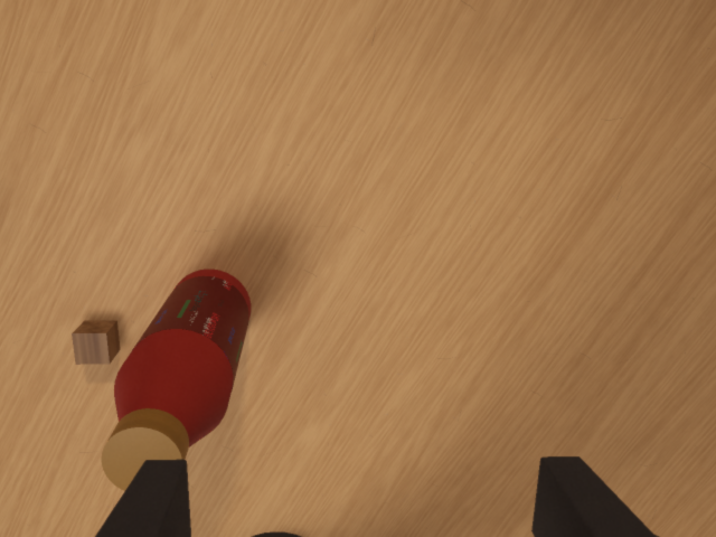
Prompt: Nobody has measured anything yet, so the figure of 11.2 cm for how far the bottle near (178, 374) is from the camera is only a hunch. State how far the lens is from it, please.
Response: Roughly 23.3 cm.

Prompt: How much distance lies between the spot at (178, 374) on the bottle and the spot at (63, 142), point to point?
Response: I'd say 17.7 cm.

